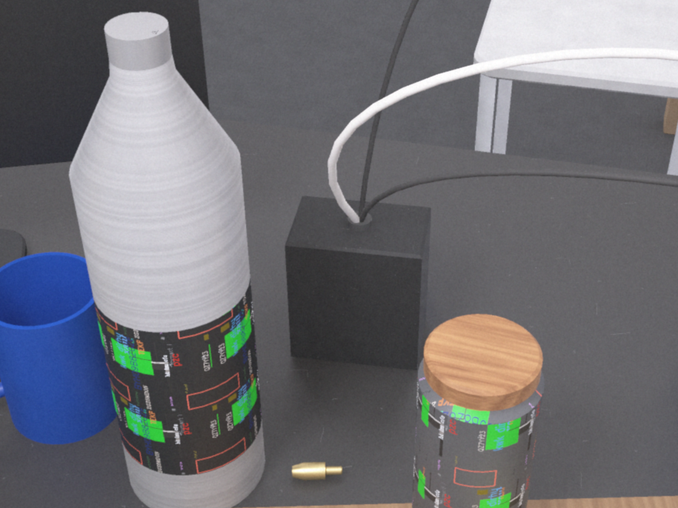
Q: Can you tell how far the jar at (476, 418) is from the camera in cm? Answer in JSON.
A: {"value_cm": 55.9}
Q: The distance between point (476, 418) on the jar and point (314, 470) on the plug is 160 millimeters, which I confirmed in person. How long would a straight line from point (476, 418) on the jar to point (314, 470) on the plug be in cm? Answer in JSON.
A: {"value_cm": 16}
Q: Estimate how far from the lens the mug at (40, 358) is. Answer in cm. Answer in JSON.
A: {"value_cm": 65.5}
